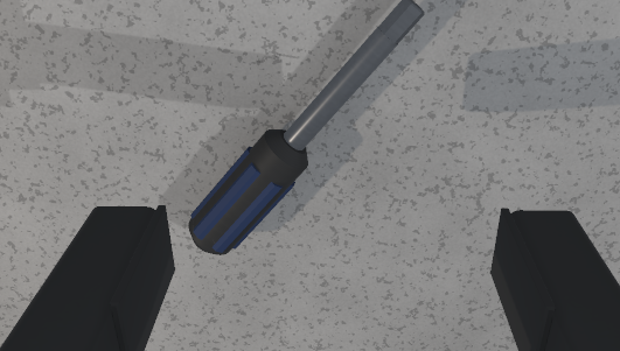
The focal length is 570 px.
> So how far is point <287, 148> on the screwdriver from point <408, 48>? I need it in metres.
0.042
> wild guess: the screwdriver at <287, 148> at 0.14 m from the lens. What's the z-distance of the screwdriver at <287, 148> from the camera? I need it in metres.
0.152
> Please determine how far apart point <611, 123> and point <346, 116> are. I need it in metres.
0.076
